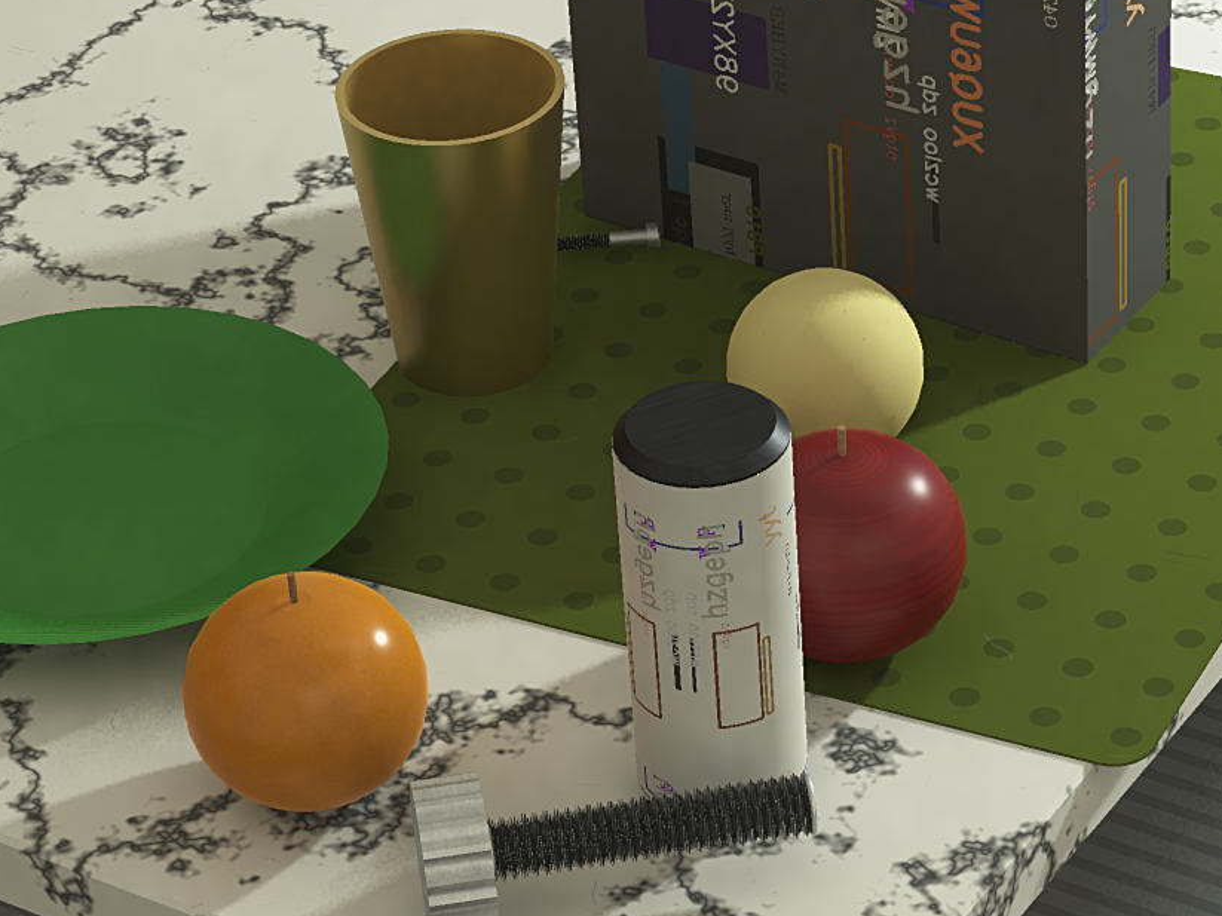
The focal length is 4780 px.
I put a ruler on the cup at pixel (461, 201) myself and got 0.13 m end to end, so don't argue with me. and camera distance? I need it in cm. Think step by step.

Physical span ≈ 13.0 cm (your figure)
Edge pixels: (449, 30), (449, 395)
Apparent span = 395 − 30 = 365 px
Distance from the camera = focal length × physical span ÷ apparent span = 4780 × 13.0 ÷ 365 = 170.2 cm
